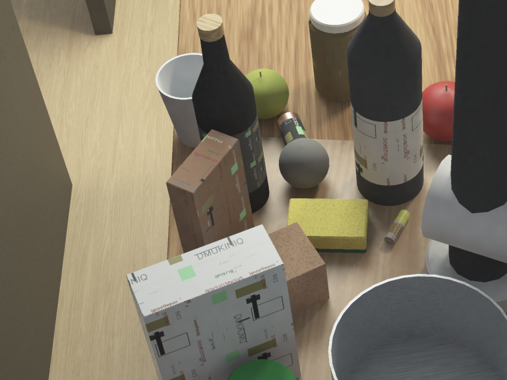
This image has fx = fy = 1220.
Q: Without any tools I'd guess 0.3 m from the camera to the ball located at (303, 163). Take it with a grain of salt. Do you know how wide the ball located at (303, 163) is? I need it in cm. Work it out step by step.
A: Distance: about 158.2 cm
Endpoints: (279, 163), (329, 163)
Apparent size = 329 - 279 = 50 px
True size = distance * apparent size / focal length = 158.2 * 50 / 1220 = 6.5 cm
